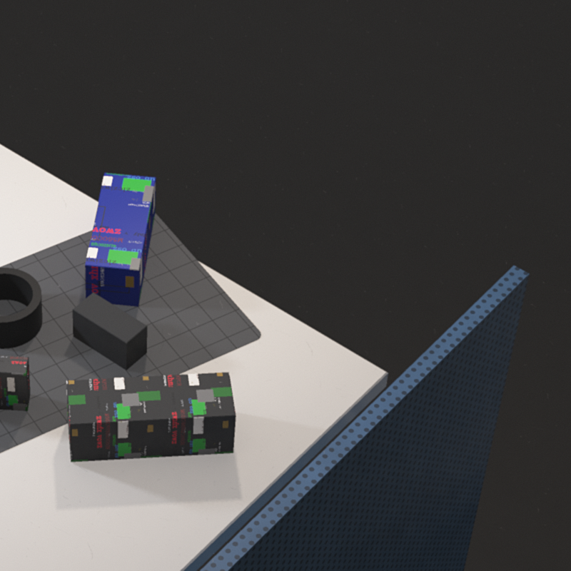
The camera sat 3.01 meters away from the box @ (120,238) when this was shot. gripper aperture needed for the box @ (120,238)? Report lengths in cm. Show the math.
Distance from the camera ~ 301.0 cm (from the question)
Opposite edges: (92, 233), (149, 243)
Span in the image = sqrt((149 - 92)**2 + (243 - 233)**2) = 58 px
Focal length ~ 1860 px
True span = distance from the camera * span in the image / focal length = 301.0 * 58 / 1860 = 9.4 cm
